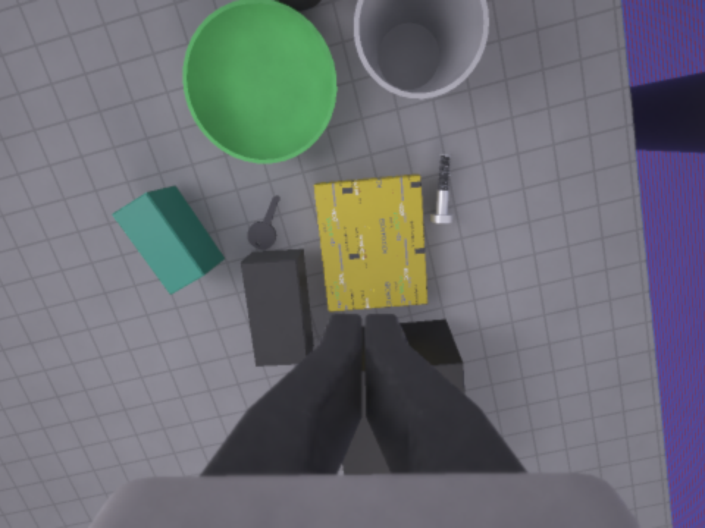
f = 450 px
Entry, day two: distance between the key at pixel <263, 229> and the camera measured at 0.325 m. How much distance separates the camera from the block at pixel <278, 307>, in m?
0.31 m from the camera.
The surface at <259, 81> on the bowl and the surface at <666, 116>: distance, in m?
Straight line: 0.378 m.
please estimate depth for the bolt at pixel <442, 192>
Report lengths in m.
That's 0.303 m.
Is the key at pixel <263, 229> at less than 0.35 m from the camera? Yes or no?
yes
